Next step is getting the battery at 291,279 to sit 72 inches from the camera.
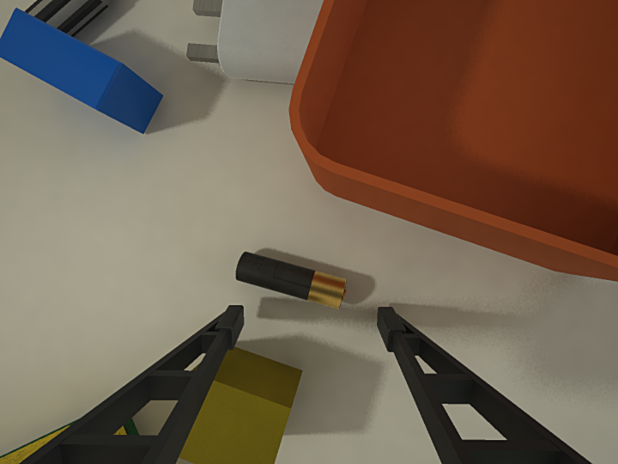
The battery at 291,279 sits 5.9 inches from the camera.
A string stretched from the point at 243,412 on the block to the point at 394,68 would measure 6.4 inches.
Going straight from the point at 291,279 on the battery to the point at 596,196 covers 5.5 inches.
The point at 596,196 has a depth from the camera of 5.8 inches.
